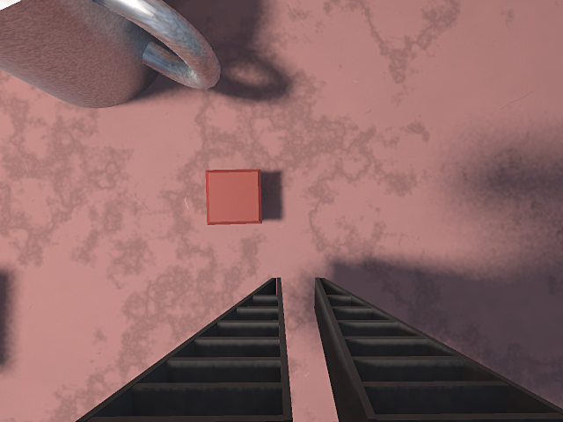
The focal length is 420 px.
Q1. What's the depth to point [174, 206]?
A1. 21 cm

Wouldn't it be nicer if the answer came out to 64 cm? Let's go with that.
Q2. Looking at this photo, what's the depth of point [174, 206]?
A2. 21 cm

